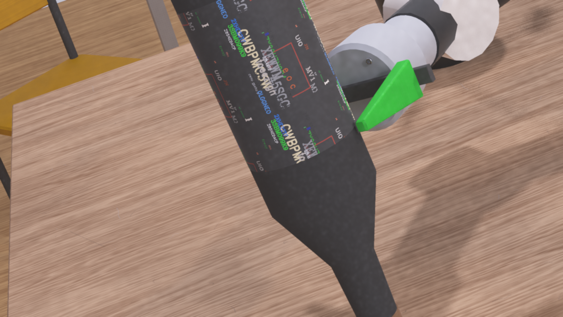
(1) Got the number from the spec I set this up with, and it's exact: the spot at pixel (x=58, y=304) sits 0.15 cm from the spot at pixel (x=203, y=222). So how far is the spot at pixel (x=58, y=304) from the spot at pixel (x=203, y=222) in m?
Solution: I think there's been a mix-up: it looks like 0.15 m, not 0.15 cm.
